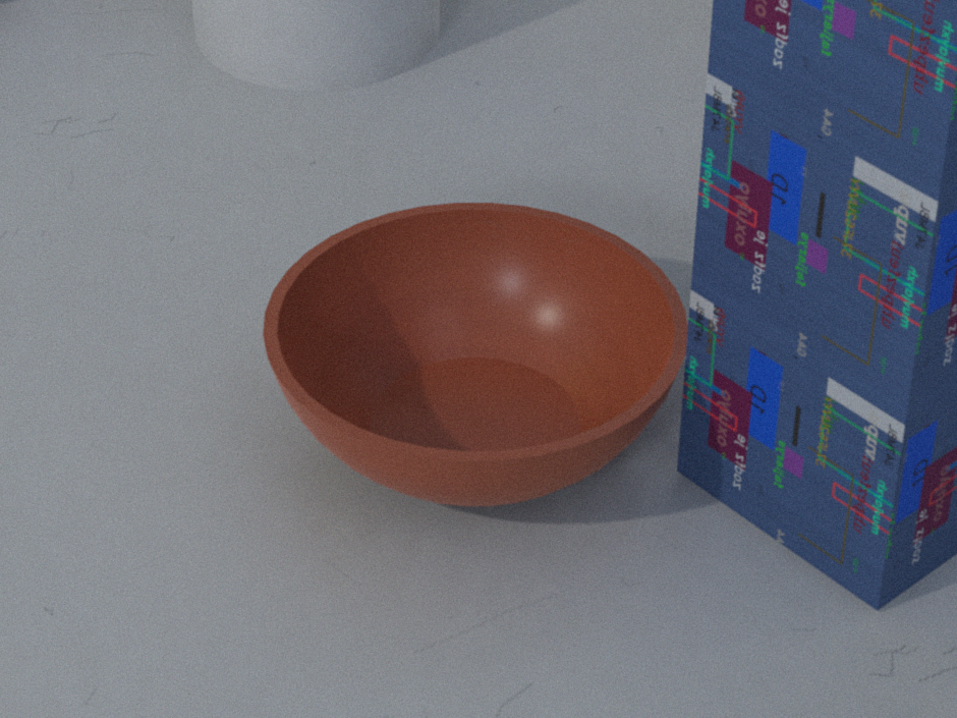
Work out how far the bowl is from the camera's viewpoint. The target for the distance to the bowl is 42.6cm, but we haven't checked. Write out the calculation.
Actual span ~ 8.9 cm
Edges: (267, 354), (685, 354)
Apparent span = 685 - 267 = 418 px
Focal length ~ 2380 px
Distance = focal length * actual span / apparent span = 2380 * 8.9 / 418 = 50.7 cm
